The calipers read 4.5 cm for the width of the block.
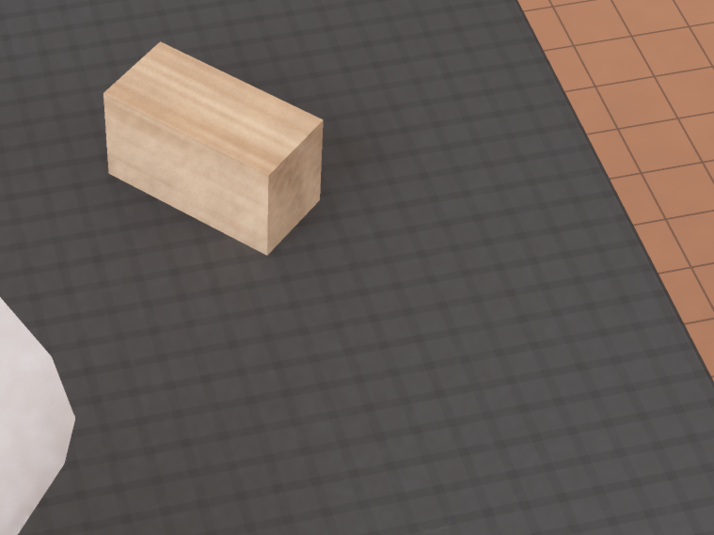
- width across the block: 4.5 cm.
